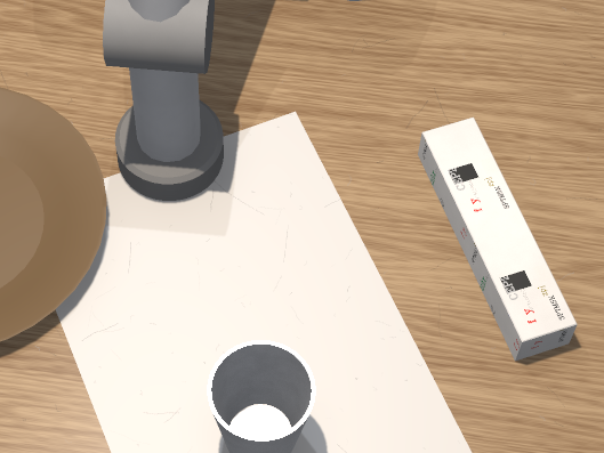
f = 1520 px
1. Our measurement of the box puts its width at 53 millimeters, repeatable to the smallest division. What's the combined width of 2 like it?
106 millimeters.
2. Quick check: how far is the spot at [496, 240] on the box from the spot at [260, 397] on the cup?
223 millimeters.
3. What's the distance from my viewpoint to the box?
1187 millimeters.
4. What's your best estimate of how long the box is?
202 millimeters.
